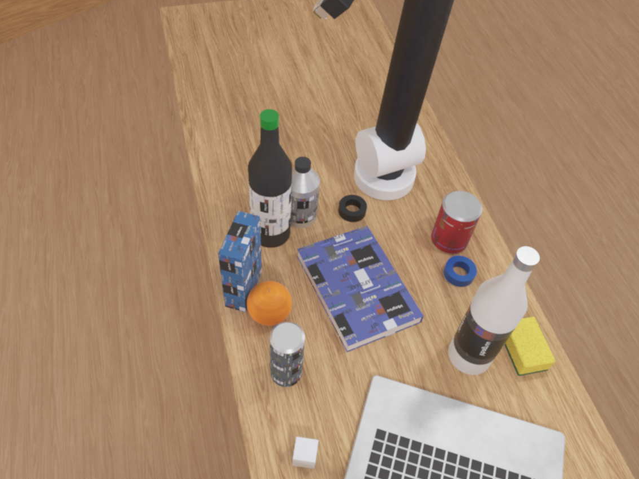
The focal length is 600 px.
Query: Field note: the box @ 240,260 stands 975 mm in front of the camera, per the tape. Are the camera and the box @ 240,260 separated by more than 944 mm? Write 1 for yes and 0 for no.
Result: 1
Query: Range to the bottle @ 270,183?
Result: 1049 mm
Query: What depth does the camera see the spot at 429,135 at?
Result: 1424 mm
